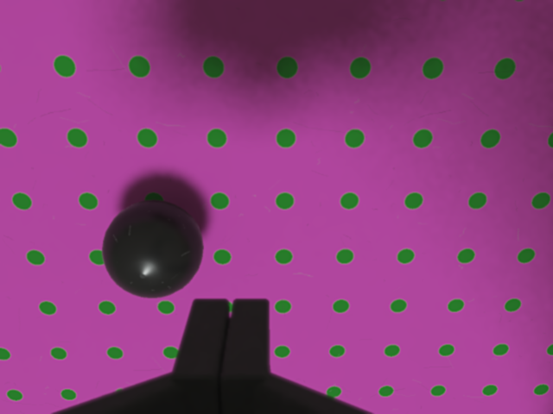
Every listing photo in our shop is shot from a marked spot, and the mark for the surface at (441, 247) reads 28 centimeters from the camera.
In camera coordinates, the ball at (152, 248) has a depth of 22 centimeters.
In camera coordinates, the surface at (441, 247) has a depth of 28 centimeters.
